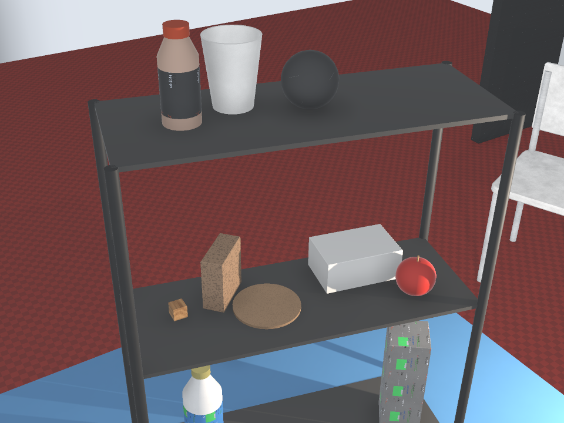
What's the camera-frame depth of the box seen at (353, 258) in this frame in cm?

around 108.8cm

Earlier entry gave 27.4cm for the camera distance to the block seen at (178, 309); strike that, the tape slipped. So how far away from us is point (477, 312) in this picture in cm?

around 108.8cm

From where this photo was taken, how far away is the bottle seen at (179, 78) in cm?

around 83.6cm

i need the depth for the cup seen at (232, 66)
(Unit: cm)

around 87.1cm

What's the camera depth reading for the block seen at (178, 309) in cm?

around 103.6cm

